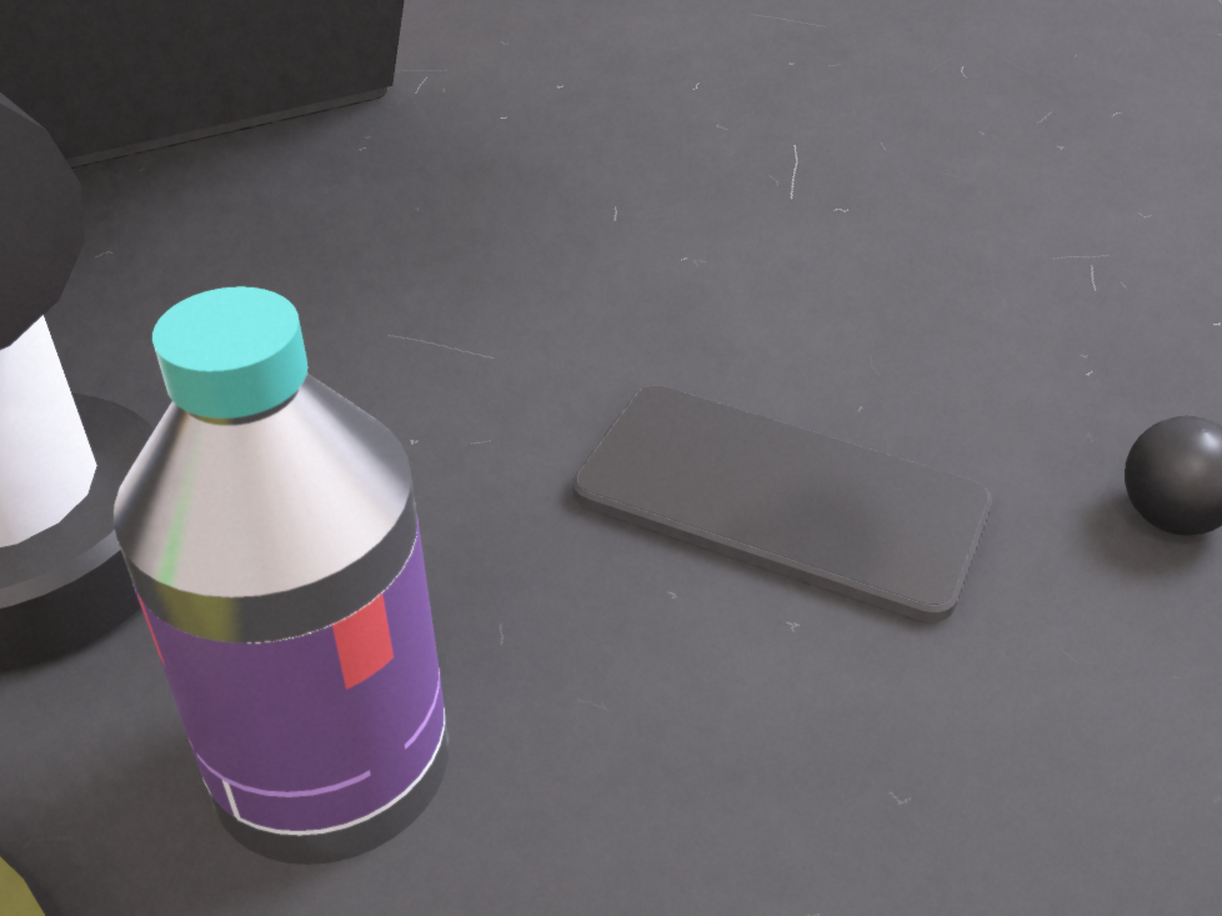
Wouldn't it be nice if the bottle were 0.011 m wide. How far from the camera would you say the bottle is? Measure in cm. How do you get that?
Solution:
Physical size ≈ 6.5 cm
Edge pixels: (146, 620), (418, 525)
Size in the image = √((418 − 146)² + (620 − 525)²) = 288 px
Focal length ≈ 1310 px
Distance from the camera = focal length × physical size / size in the image = 1310 × 6.5 / 288 = 29.6 cm
